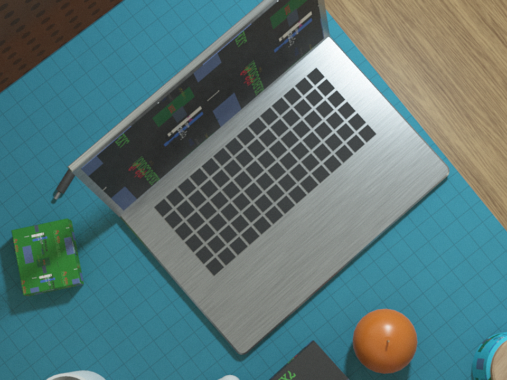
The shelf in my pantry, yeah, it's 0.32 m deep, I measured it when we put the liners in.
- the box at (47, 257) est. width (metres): 0.07
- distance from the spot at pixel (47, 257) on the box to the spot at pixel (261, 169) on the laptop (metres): 0.28
